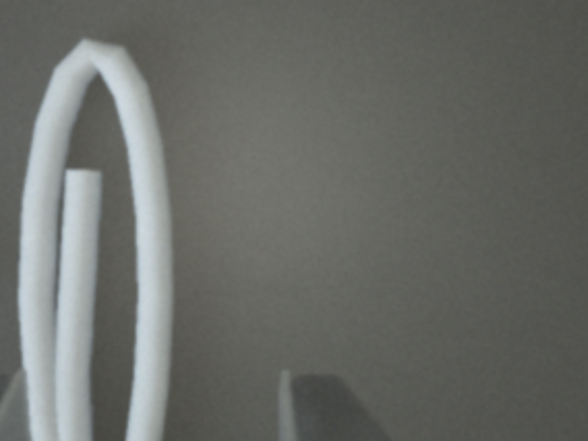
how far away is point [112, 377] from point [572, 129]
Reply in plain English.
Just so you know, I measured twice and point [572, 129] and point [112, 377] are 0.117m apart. According to the information above, 0.117m.
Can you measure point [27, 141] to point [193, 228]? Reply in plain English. Straight line: 0.042m.
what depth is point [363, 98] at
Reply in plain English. That's 0.167m.
